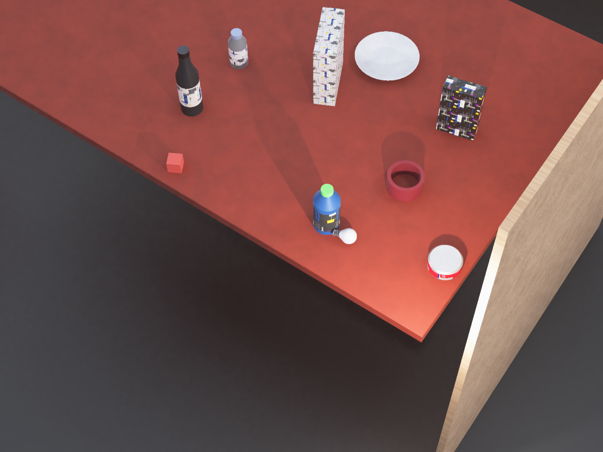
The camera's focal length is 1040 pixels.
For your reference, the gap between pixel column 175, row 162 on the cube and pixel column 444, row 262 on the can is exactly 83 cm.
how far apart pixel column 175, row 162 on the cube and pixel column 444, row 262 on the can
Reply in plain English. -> From pixel column 175, row 162 on the cube to pixel column 444, row 262 on the can it is 83 cm.
